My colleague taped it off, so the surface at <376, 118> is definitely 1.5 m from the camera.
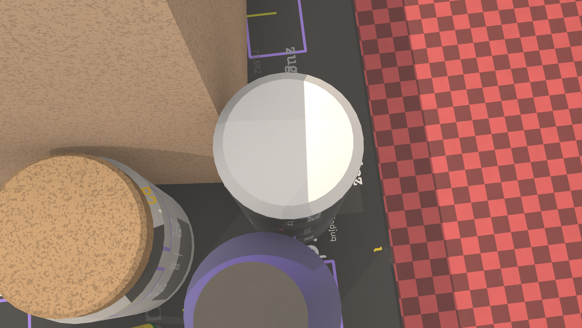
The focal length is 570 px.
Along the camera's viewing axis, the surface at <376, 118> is 1.5 m out.
